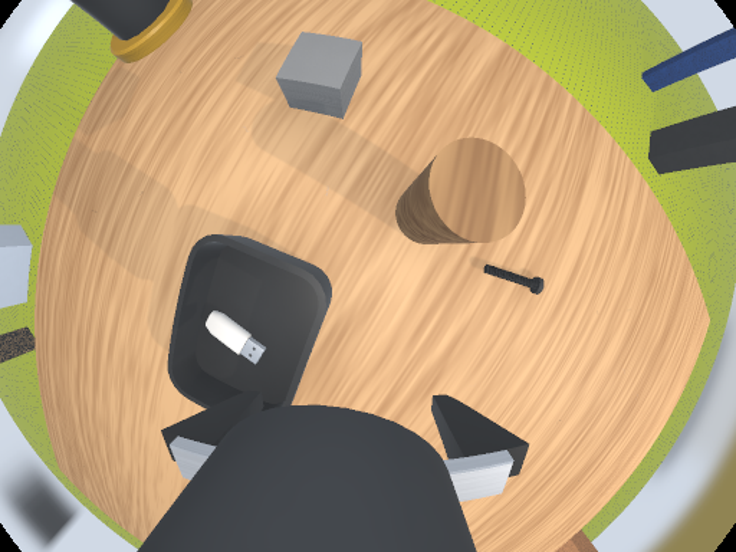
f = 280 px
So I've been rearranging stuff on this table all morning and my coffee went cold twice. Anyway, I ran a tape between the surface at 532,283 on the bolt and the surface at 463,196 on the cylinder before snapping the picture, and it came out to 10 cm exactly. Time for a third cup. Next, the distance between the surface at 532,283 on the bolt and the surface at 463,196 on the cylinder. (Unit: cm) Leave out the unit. 10
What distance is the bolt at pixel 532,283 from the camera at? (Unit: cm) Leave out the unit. 14
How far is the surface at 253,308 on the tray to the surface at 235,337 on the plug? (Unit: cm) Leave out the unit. 2
